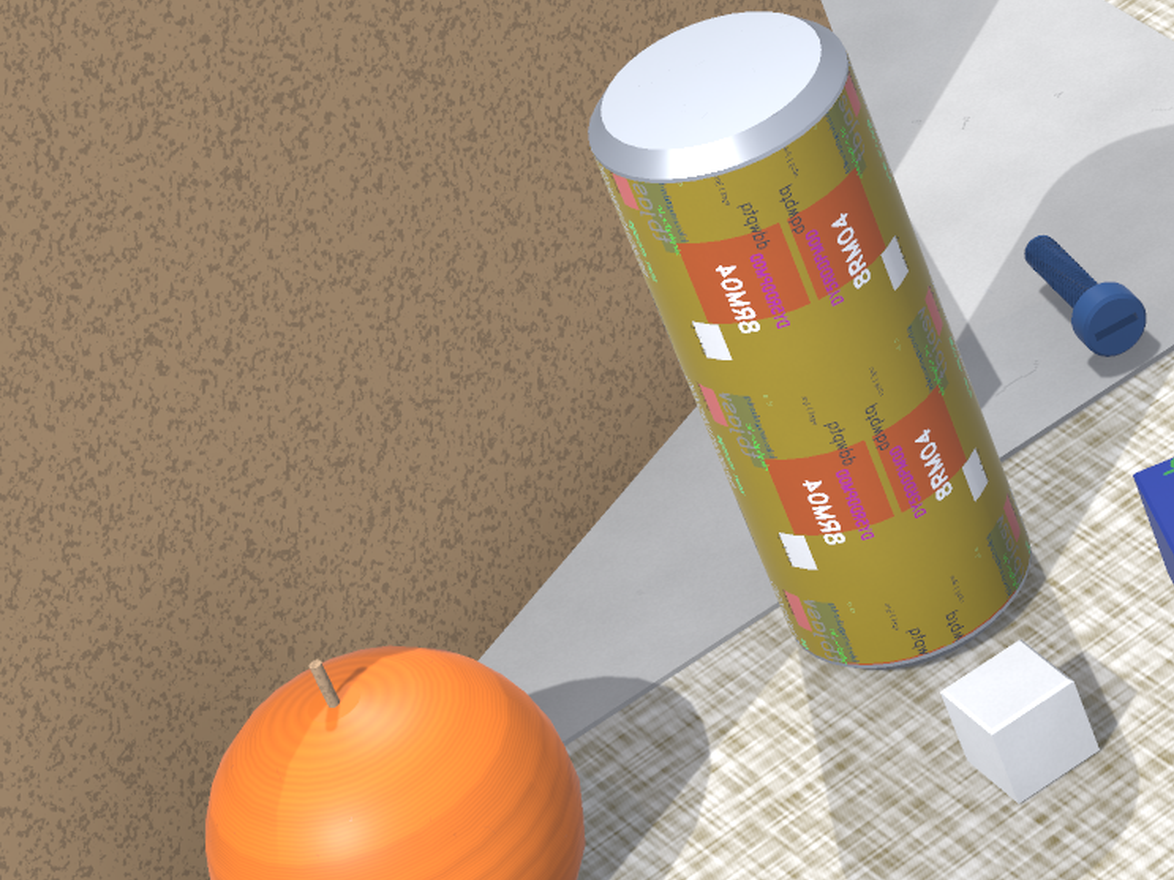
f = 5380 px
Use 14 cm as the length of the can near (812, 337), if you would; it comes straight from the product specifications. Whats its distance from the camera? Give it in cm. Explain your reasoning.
Actual size ≈ 14.0 cm (given)
Edges: (688, 27), (947, 652)
Size in the image = √((947 − 688)² + (652 − 27)²) = 677 px
Depth = focal length × actual size ÷ size in the image = 5380 × 14.0 ÷ 677 = 111.3 cm
